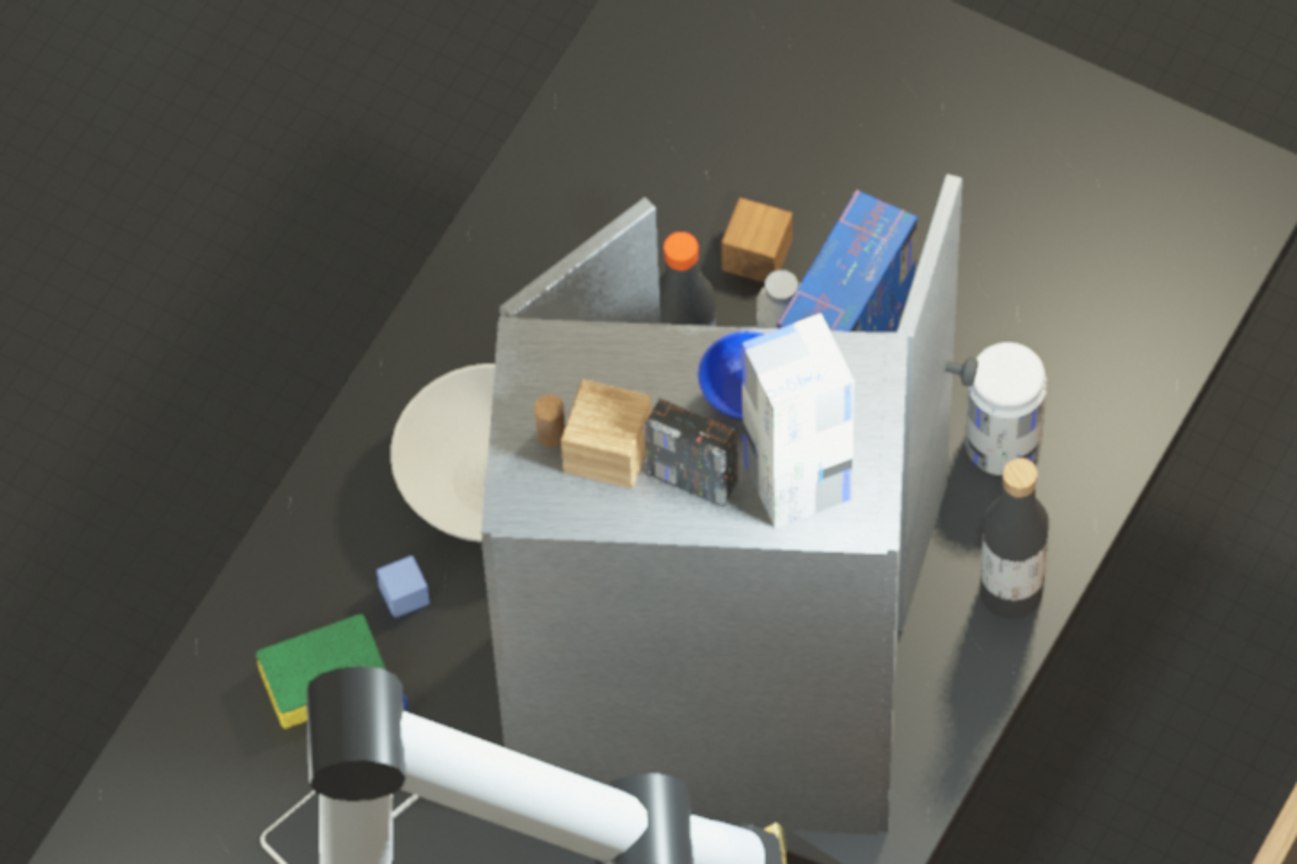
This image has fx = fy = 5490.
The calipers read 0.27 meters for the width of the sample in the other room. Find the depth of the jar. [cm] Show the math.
True size: about 7.1 cm
Edges: (967, 405), (1043, 412)
Apparent size = sqrt((1043 - 967)^2 + (412 - 405)^2) = 76 px
Distance = focal length * true size / apparent size = 5490 * 7.1 / 76 = 512.9 cm
